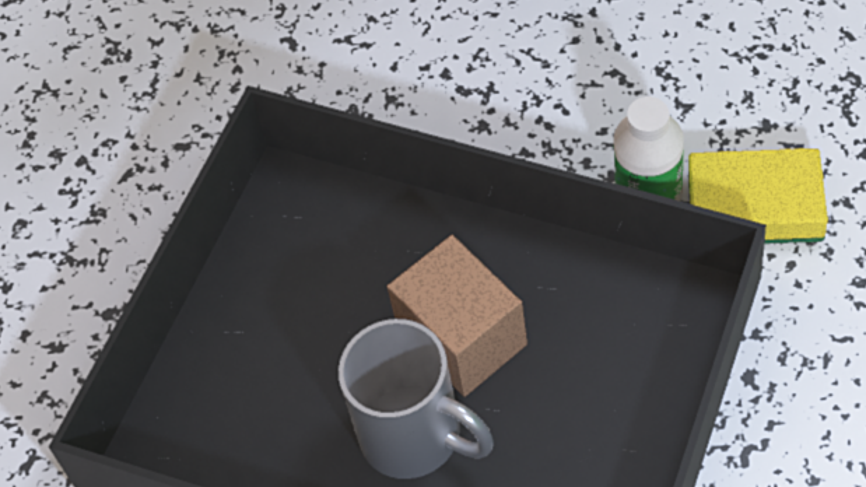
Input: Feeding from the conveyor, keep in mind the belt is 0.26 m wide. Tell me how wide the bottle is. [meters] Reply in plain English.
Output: Looks like 0.05 m.
